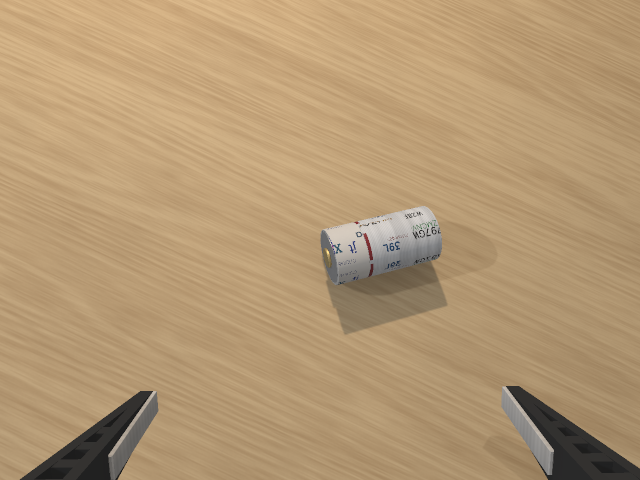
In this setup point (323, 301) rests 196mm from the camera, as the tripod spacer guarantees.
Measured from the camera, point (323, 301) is 196mm away.
